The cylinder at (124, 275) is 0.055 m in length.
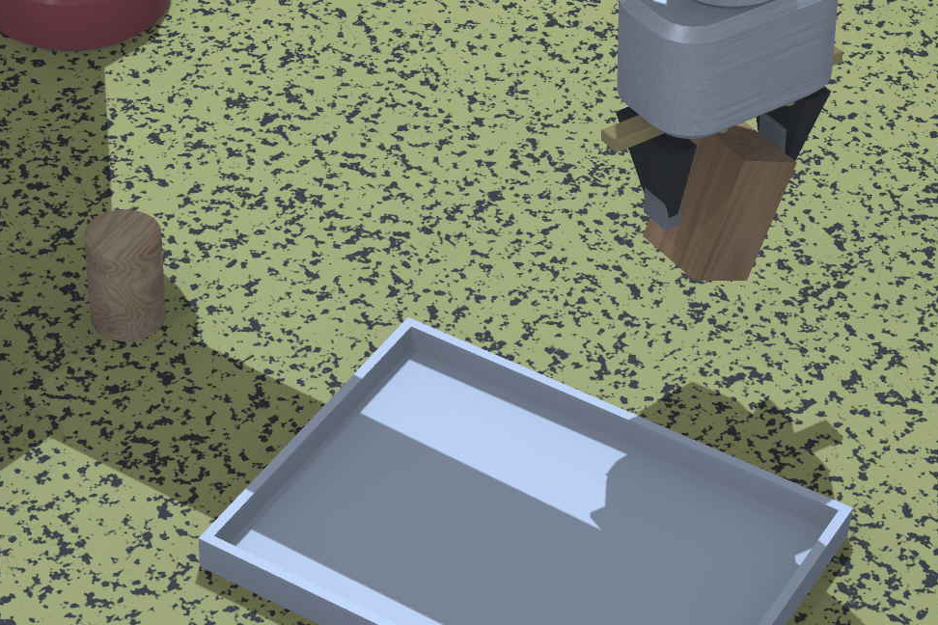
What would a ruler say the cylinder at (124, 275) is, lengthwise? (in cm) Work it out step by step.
True span ≈ 5.5 cm (your figure)
So the length is 5.5 cm.
